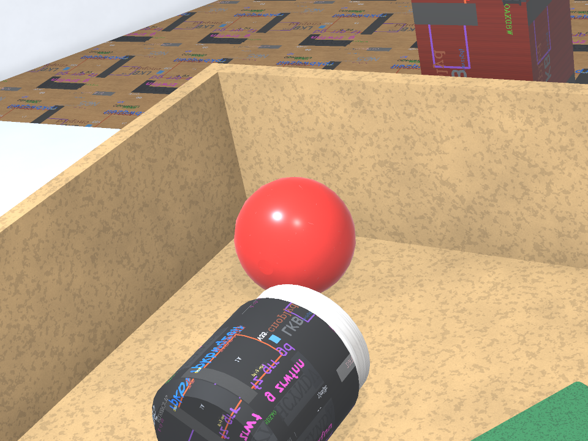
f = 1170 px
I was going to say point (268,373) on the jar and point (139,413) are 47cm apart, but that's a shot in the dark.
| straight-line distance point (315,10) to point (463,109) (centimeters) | 270 |
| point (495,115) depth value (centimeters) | 69 |
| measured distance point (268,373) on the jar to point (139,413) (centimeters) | 14 |
